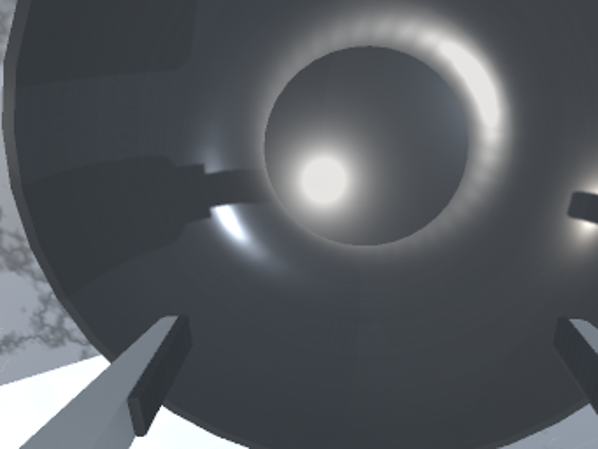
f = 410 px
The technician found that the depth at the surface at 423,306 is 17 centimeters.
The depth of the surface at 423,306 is 17 centimeters.
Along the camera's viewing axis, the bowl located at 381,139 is 15.4 centimeters out.
